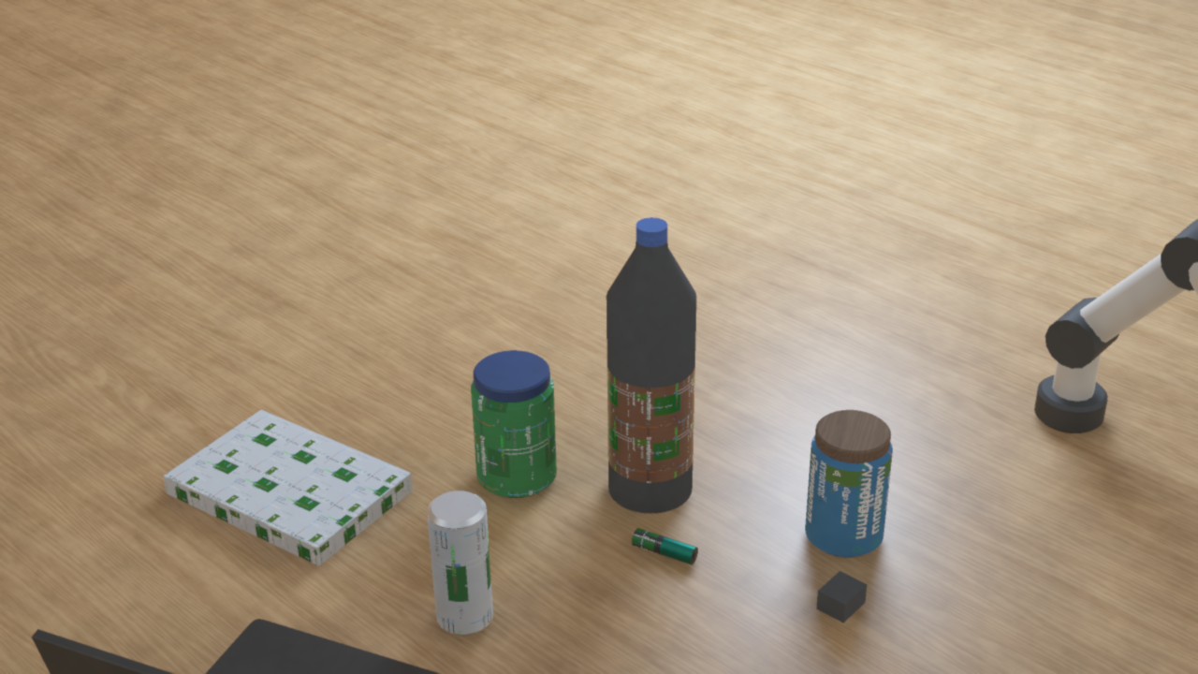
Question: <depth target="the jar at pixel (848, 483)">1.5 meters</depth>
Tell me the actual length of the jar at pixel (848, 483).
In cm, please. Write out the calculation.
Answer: Depth ≈ 150.0 cm (given)
Edge pixels: (843, 556), (854, 410)
Size in pixels = √((854 - 843)² + (556 - 410)²) = 146 px
Focal length ≈ 1570 px
Real size = depth · size in pixels / focal length = 150.0 · 146 / 1570 = 13.9 cm
